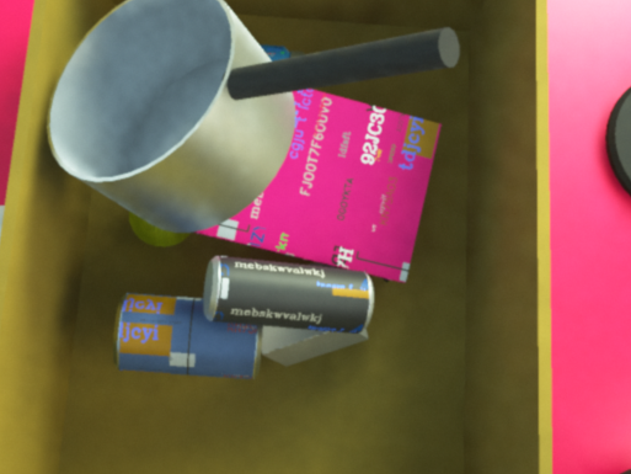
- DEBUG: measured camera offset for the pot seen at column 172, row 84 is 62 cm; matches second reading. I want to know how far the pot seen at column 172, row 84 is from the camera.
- 62 cm
